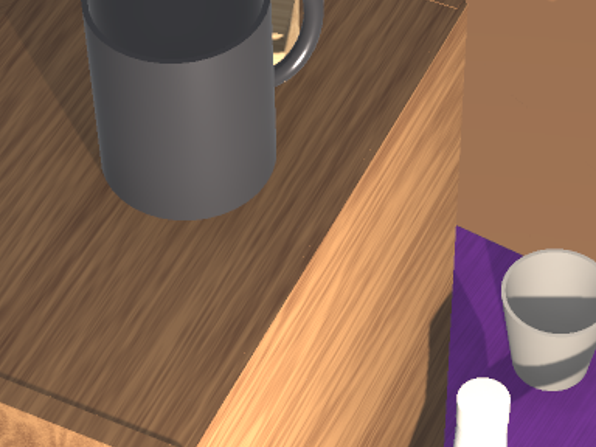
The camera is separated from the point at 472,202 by 257.5 cm.
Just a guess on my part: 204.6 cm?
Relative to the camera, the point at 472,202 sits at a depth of 257.5 cm.
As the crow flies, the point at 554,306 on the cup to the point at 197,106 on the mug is 67.1 cm.
